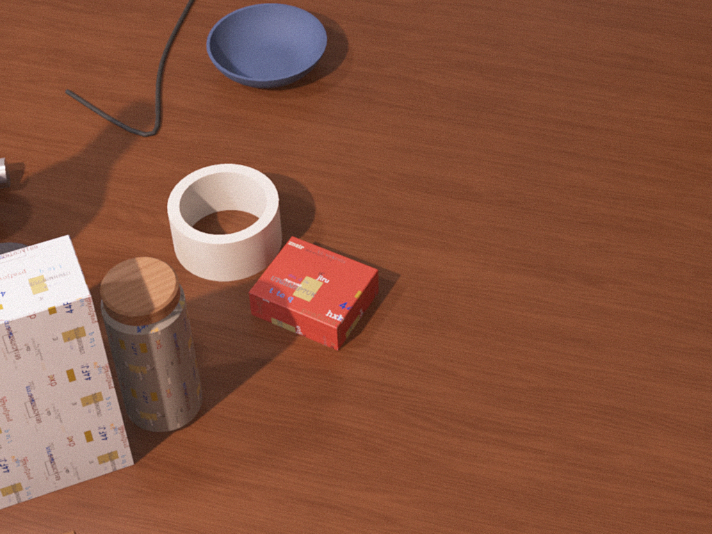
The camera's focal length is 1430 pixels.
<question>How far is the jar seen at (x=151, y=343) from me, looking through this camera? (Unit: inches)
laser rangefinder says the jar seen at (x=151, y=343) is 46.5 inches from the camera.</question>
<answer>46.5</answer>
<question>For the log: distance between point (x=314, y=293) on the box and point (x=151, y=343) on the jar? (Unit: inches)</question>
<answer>8.3</answer>
